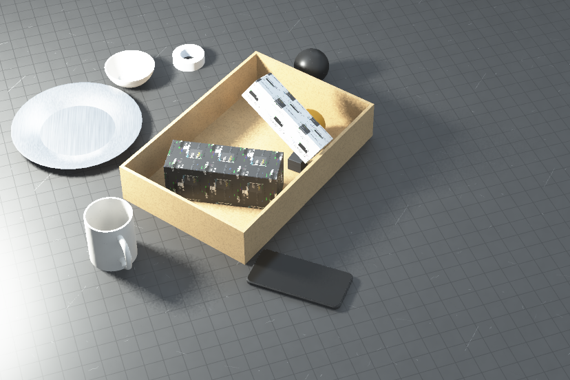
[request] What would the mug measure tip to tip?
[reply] about 0.4 ft
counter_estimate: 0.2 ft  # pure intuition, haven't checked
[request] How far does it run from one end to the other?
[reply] about 0.4 ft
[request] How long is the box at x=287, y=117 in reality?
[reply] about 0.5 ft
